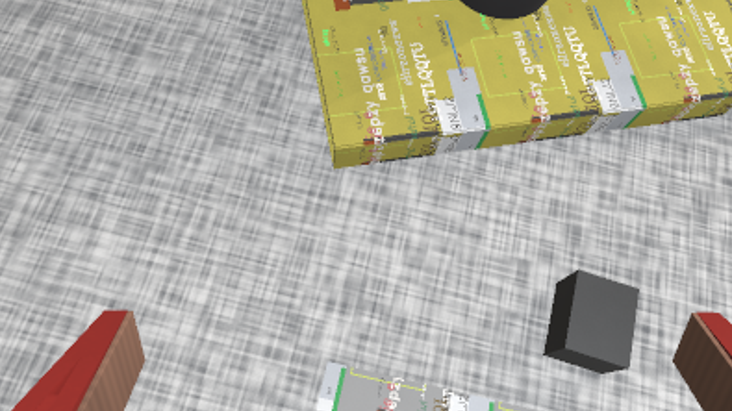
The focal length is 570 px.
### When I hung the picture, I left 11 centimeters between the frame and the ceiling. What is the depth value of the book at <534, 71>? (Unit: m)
0.29 meters

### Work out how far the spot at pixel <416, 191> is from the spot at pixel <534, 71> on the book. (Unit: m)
0.086 meters

